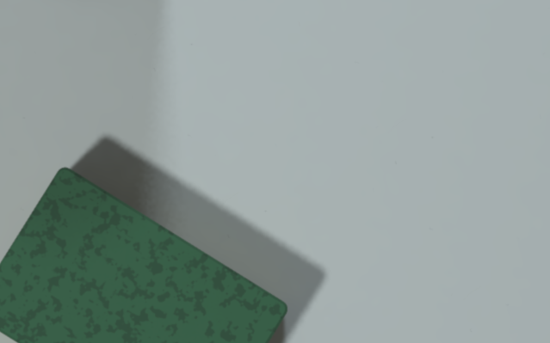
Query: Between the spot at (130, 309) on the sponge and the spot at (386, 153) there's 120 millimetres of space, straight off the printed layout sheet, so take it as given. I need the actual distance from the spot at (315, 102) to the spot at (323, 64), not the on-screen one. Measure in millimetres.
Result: Roughly 15 millimetres.
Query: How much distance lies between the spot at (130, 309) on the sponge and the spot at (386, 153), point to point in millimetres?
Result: 120 millimetres.
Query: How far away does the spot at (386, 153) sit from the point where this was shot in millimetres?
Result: Roughly 1004 millimetres.
